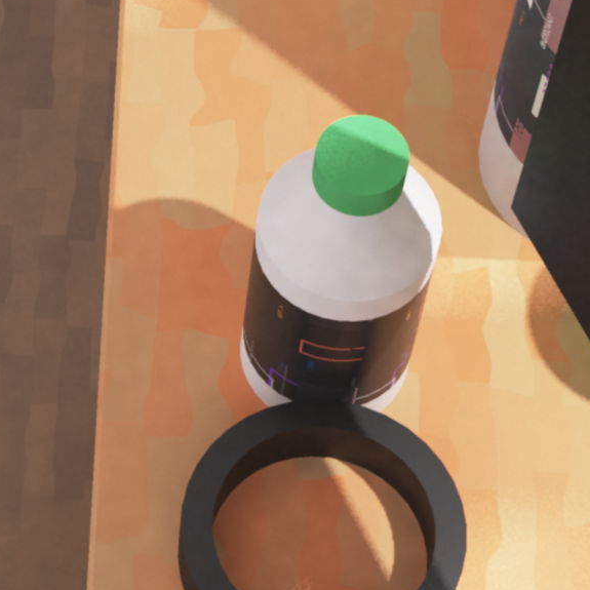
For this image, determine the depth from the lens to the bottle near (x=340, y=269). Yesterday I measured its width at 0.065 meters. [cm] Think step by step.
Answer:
Physical size ≈ 6.5 cm (from the question)
Edge pixels: (252, 252), (431, 276)
Apparent size = √((431 − 252)² + (276 − 252)²) = 181 px
Focal length ≈ 2620 px
Depth = focal length × physical size / apparent size = 2620 × 6.5 / 181 = 94.1 cm
